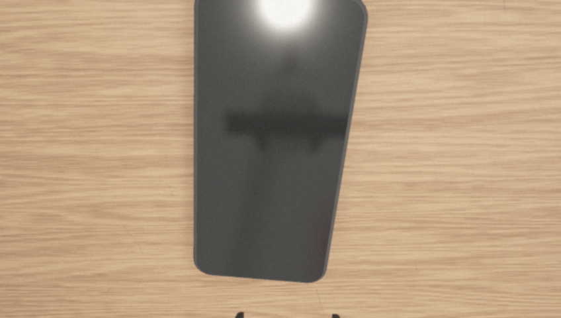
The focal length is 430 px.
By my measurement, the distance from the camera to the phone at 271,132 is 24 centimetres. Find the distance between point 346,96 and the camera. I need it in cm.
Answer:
23
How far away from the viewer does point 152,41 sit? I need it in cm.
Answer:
23
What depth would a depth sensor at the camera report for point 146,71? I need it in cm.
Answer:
23.7
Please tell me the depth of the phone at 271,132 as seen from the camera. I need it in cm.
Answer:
24
